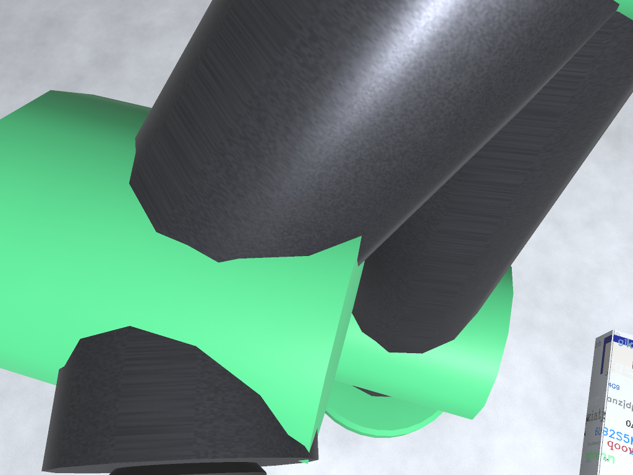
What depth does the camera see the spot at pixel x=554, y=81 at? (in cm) Approx. 12.9 cm.
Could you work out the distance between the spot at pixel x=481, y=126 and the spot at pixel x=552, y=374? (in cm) Approx. 41.6 cm.
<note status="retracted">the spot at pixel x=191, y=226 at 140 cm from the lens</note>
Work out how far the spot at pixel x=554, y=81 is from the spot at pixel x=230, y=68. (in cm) Approx. 8.1 cm.
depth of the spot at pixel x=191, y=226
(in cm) Approx. 13.7 cm.
